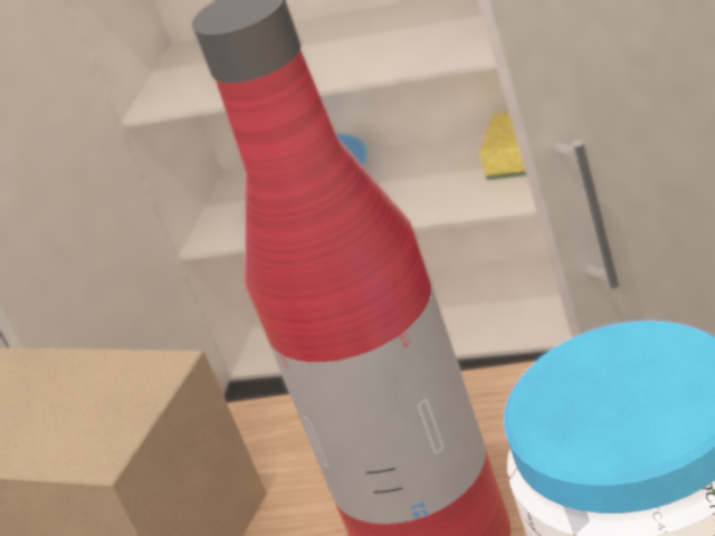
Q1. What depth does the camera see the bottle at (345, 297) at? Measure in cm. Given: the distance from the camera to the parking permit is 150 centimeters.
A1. ~50.4 centimetres

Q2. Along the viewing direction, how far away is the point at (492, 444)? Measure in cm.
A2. ~63.9 centimetres

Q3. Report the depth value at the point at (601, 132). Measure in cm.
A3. ~144.6 centimetres

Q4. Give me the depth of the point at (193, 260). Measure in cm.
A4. ~202.6 centimetres

